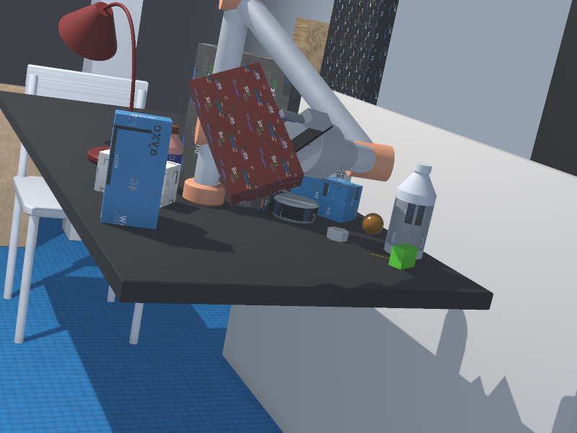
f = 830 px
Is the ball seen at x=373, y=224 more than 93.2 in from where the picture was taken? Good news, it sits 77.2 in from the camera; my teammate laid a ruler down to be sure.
No.
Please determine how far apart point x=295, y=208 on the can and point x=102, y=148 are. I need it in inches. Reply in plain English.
Straight line: 24.7 in.
